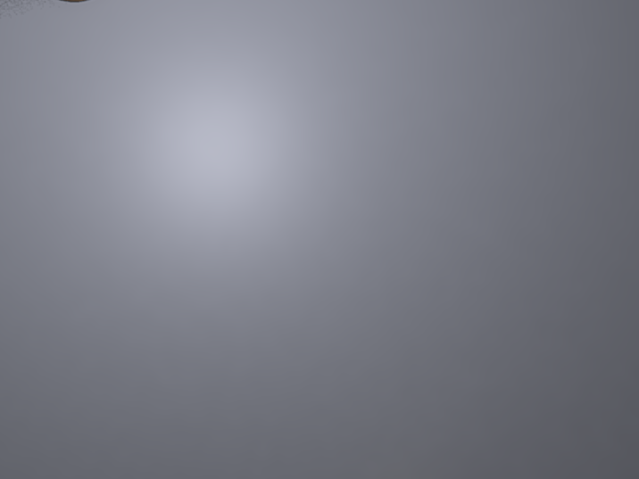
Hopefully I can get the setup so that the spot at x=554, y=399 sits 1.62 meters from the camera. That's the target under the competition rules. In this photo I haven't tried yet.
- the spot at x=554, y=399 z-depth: 1.31 meters
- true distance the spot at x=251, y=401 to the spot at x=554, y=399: 0.19 meters
